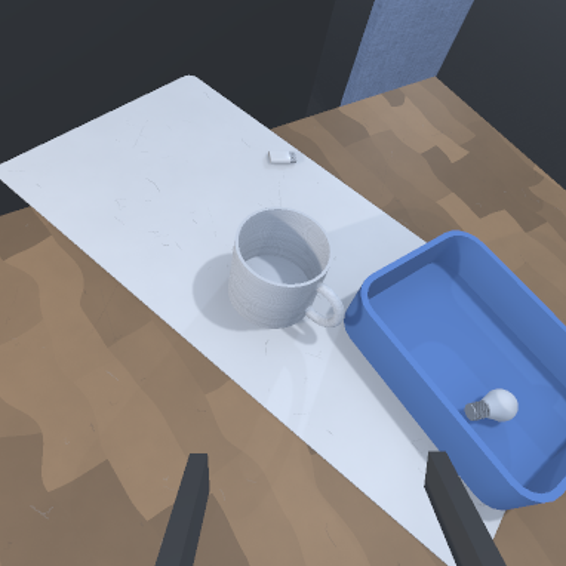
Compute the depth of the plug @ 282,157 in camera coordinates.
58.1cm
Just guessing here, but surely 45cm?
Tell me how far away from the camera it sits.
58.1cm
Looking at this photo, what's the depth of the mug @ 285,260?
49.9cm
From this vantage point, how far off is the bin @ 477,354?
47.8cm
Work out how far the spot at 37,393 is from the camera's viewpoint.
38.4cm
